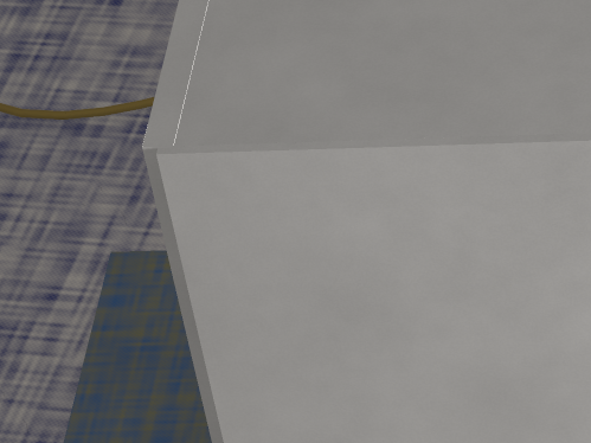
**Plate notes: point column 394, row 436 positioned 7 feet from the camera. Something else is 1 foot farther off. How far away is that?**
8 feet

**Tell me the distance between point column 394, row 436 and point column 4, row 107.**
3 feet

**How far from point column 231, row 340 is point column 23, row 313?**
3 feet

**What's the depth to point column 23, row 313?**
10 feet

